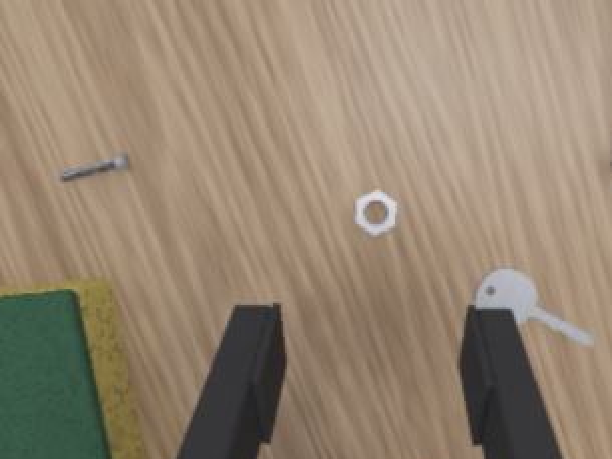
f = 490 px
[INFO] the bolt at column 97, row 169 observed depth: 22.6 centimeters
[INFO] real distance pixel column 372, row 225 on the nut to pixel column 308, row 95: 6 centimeters
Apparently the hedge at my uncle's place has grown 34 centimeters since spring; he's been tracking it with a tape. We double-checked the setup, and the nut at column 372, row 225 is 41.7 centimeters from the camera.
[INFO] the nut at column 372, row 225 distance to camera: 41.7 centimeters
